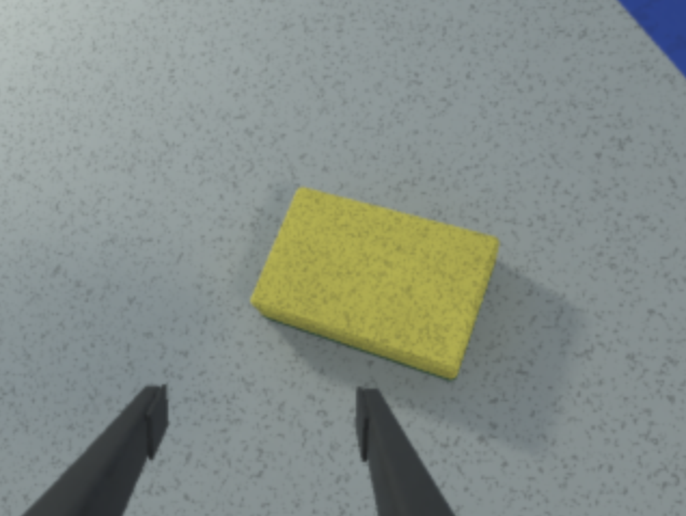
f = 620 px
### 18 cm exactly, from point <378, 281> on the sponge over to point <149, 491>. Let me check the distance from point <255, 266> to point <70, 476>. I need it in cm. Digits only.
24.8

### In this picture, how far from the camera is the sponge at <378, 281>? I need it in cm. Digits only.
33.9

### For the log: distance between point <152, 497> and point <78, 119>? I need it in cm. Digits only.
28.1

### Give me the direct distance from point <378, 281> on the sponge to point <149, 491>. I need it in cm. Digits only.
18

